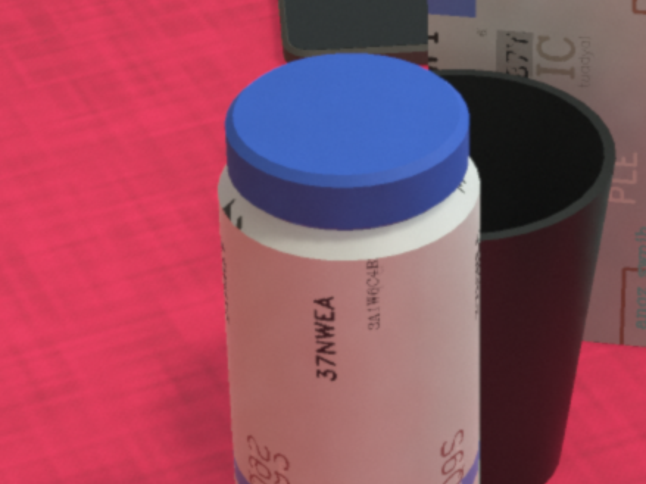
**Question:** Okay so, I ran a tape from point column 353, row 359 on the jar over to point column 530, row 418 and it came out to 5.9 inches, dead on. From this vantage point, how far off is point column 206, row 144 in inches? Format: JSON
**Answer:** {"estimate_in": 48.6}

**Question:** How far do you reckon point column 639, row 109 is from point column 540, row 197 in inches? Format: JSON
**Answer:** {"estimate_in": 2}

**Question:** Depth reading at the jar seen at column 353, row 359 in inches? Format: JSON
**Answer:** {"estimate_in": 34.4}

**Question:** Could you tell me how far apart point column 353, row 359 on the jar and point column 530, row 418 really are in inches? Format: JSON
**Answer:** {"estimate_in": 5.9}

